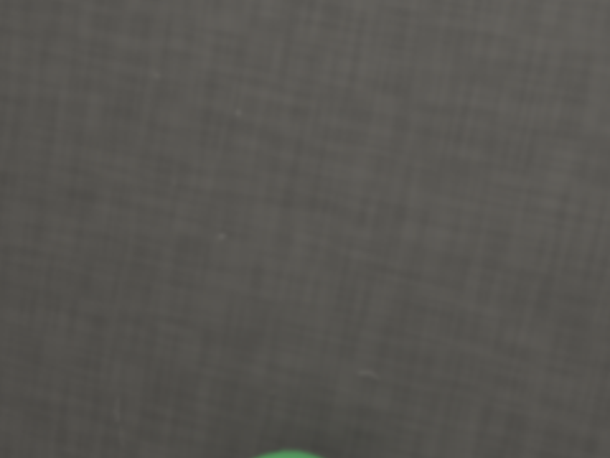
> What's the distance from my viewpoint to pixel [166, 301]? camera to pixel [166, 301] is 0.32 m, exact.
0.32 m.
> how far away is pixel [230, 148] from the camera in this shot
Roughly 0.309 m.
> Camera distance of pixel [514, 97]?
Roughly 0.276 m.
